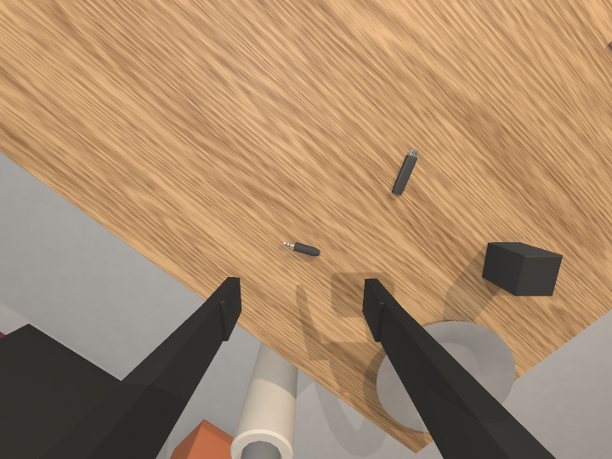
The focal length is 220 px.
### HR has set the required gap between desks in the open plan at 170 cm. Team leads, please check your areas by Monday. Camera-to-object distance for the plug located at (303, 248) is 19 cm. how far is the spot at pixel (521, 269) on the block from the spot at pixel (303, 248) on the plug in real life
16.4 cm

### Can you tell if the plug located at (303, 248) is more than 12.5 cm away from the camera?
yes

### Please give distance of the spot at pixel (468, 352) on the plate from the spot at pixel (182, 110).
33.8 cm

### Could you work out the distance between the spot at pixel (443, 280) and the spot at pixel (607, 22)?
21.9 cm

